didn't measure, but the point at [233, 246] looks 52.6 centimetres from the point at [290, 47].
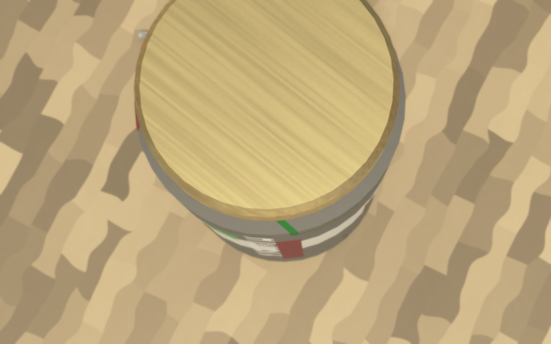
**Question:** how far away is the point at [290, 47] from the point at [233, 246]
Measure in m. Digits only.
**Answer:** 0.133

